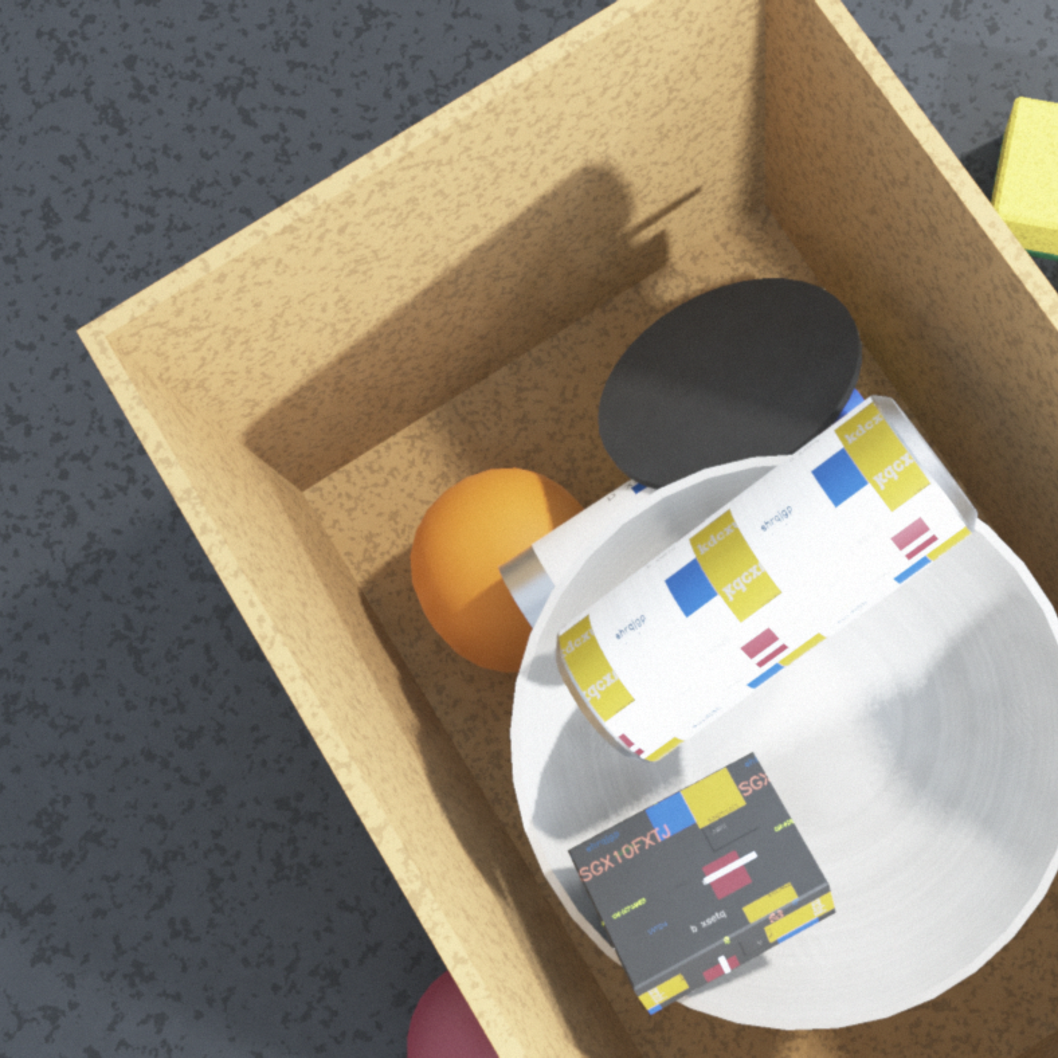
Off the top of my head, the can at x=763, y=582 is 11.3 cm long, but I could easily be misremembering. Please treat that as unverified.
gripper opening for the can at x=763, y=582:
5.1 cm
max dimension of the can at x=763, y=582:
13.4 cm
